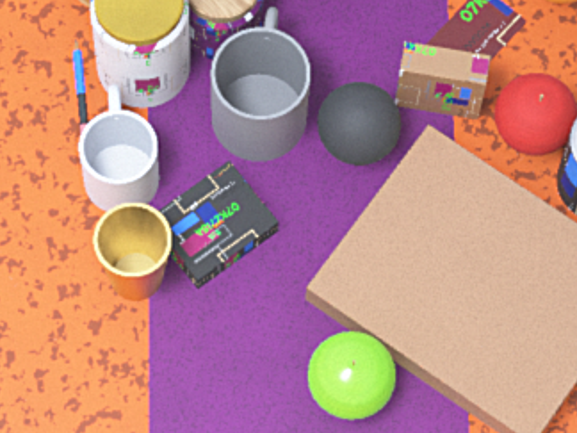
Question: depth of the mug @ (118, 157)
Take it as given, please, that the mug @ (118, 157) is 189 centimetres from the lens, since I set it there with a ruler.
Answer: 189 centimetres.

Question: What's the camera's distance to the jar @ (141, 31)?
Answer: 179 centimetres.

